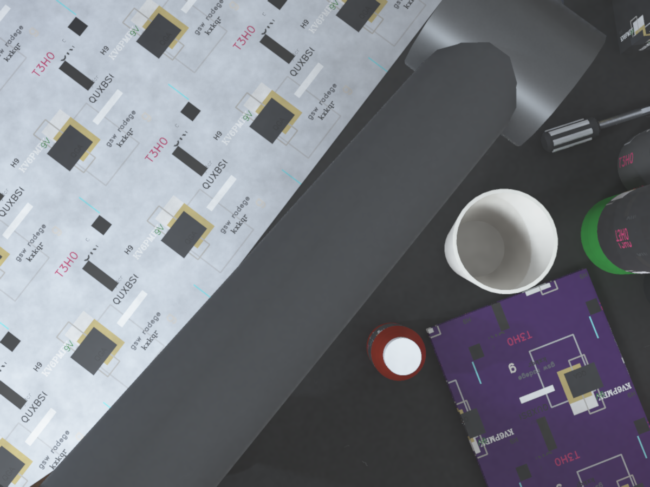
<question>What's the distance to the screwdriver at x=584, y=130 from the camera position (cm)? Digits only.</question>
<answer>67.1</answer>
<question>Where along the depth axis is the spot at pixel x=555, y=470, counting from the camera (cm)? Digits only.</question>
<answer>65.9</answer>
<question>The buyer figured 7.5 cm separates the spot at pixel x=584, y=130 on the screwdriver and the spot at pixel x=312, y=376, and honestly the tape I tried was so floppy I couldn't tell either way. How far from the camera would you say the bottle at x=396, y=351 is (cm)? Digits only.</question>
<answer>58.1</answer>
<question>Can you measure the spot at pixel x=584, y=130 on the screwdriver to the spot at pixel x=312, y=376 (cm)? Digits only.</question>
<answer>34.8</answer>
